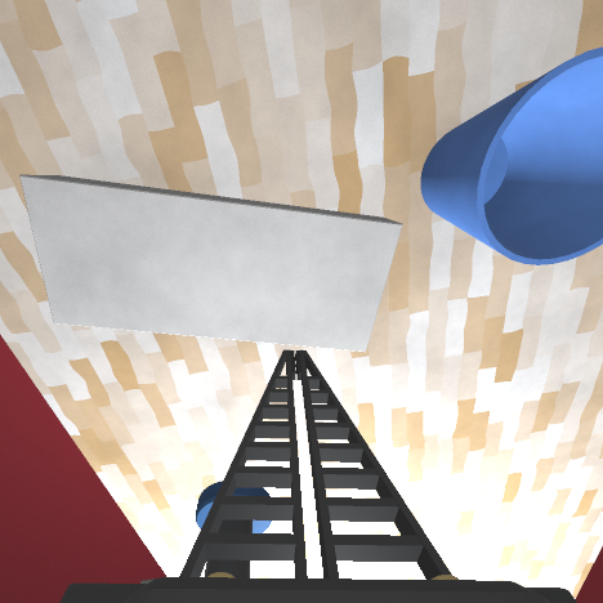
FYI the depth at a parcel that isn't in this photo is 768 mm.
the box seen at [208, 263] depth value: 187 mm.
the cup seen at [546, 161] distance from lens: 194 mm.
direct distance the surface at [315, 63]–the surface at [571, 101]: 137 mm.
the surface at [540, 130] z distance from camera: 188 mm.
